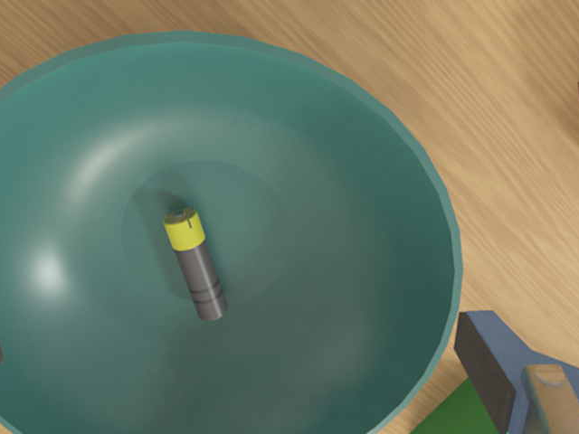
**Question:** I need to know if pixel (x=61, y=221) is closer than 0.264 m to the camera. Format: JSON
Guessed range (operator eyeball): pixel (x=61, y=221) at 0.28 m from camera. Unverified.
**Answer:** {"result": true}

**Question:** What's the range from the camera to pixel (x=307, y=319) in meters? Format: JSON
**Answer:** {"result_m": 0.238}

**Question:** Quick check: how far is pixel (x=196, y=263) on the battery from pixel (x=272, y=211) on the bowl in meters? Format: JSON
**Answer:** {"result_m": 0.039}

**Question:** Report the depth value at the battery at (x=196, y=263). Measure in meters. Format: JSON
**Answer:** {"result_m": 0.212}

